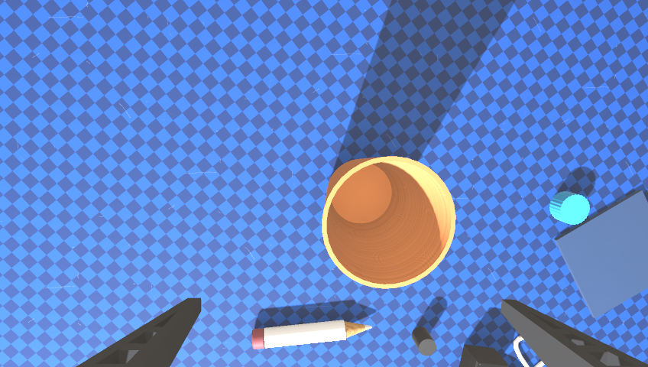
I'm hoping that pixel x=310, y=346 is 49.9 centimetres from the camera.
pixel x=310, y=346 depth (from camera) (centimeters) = 40.8
